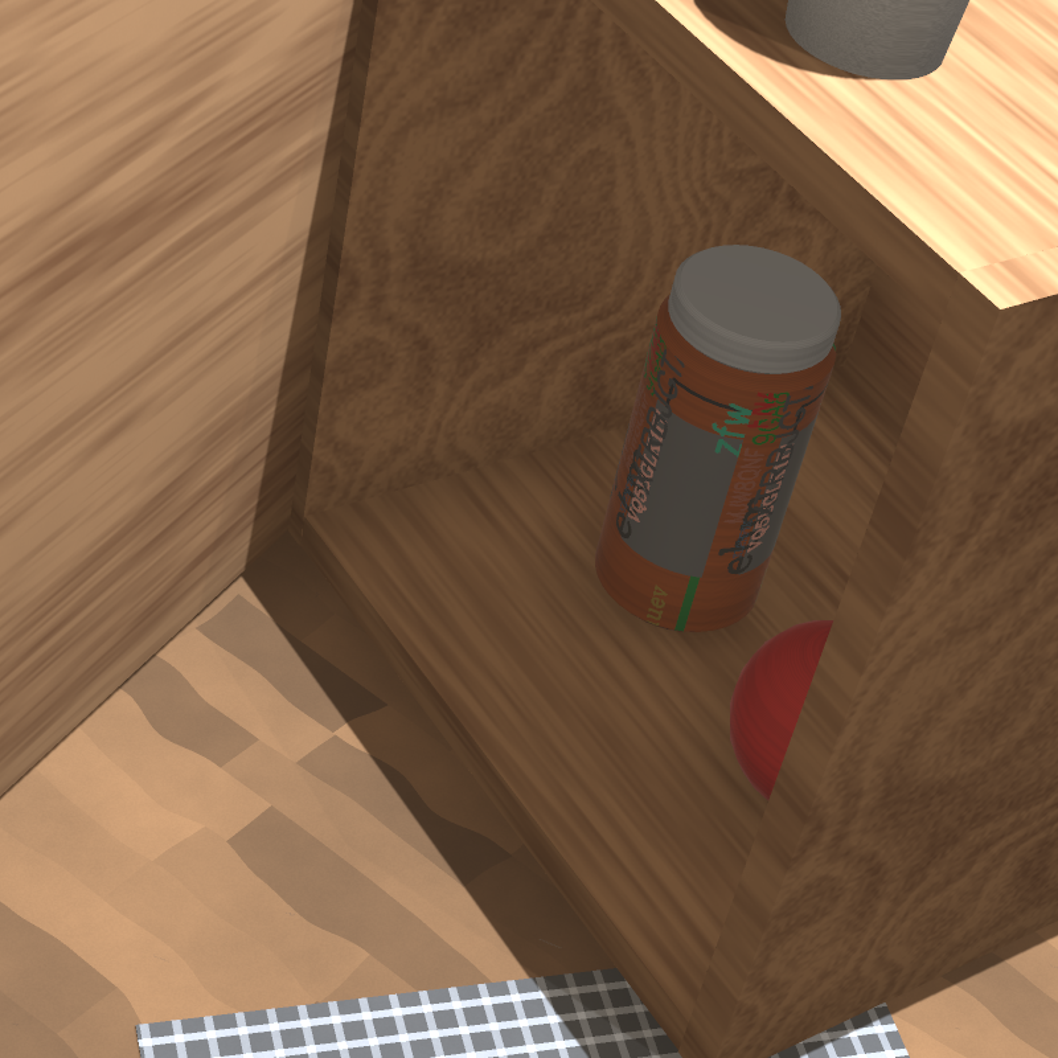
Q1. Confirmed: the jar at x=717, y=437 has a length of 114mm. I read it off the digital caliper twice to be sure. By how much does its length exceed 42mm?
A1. 72mm

